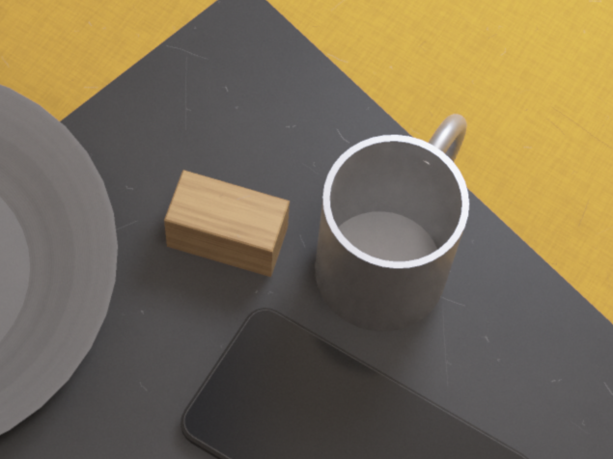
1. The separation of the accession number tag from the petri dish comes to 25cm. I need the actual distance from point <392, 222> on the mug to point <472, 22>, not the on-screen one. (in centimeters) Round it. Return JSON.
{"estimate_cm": 13}
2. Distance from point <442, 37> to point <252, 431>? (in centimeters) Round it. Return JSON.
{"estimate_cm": 25}
